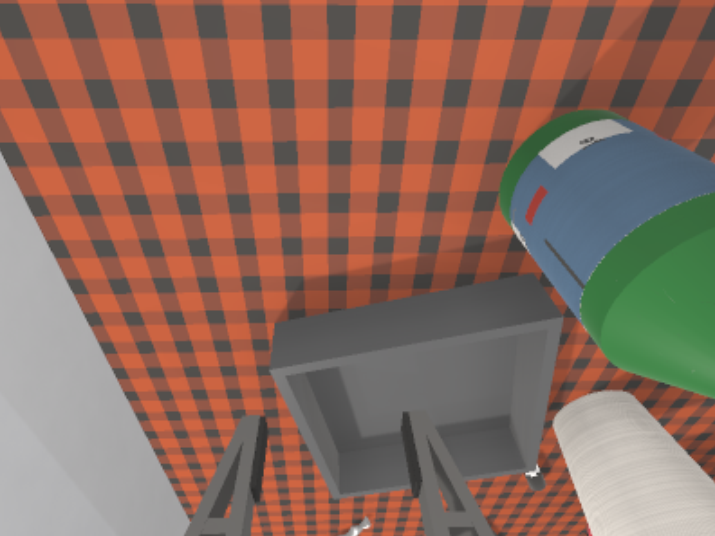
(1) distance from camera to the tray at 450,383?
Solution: 27.3 cm.
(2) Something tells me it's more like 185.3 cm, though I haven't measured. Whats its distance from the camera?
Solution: 27.3 cm.
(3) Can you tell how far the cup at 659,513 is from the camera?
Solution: 22.1 cm.
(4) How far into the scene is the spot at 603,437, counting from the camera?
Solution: 26.7 cm.
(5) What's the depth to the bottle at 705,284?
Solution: 10.7 cm.
